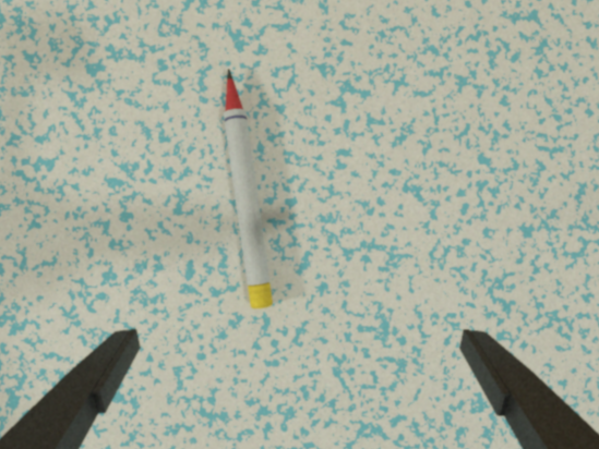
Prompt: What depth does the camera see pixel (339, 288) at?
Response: 24 centimeters

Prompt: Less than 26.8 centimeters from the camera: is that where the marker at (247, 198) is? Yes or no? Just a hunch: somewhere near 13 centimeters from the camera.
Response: yes

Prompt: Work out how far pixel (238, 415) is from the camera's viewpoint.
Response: 23.3 centimeters

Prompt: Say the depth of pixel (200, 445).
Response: 23.1 centimeters

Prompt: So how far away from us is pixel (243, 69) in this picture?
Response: 24.1 centimeters

